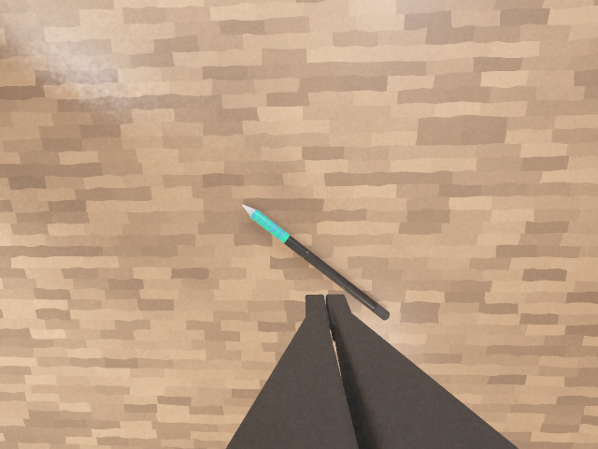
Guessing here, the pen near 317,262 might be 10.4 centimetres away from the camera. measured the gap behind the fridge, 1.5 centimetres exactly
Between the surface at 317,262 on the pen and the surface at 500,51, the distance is 18.8 centimetres.
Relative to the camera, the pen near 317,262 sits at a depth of 17.9 centimetres.
